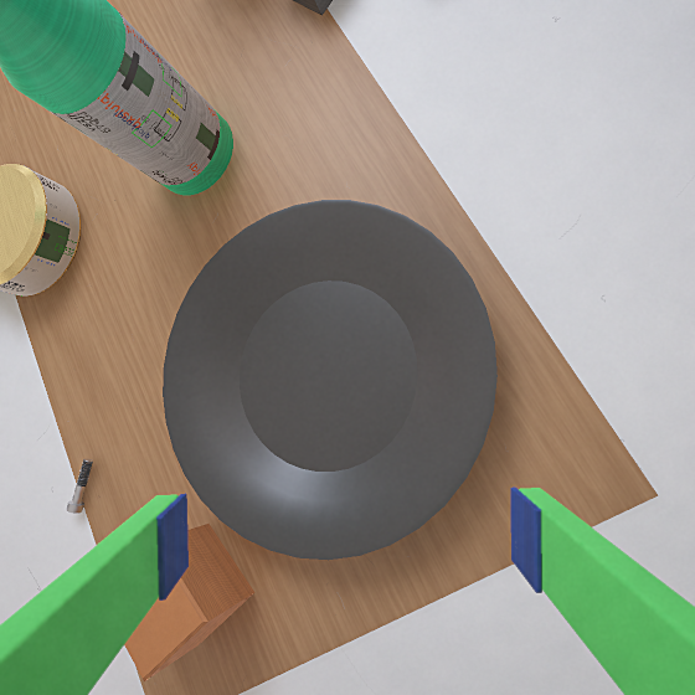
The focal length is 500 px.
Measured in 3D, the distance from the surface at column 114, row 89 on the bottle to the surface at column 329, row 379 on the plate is 17.3 centimetres.
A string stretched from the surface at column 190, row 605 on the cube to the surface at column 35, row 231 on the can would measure 24.4 centimetres.
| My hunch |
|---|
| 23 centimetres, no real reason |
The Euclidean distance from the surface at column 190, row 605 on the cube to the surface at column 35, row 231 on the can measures 24.4 centimetres.
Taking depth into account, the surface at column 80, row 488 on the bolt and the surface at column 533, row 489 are 28.8 centimetres apart.
